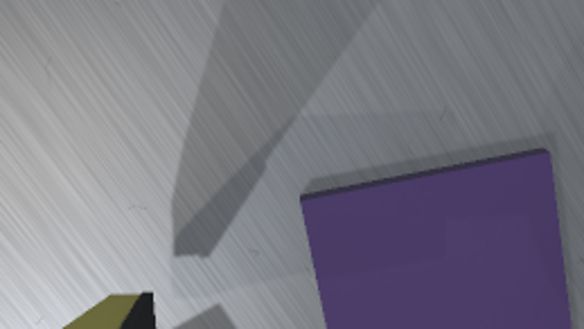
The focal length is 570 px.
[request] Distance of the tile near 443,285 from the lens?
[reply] approximately 11.5 centimetres
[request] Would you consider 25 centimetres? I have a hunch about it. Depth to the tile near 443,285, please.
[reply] approximately 11.5 centimetres
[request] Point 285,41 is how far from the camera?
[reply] approximately 10.6 centimetres
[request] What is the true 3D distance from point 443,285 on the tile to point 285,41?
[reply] approximately 5.7 centimetres
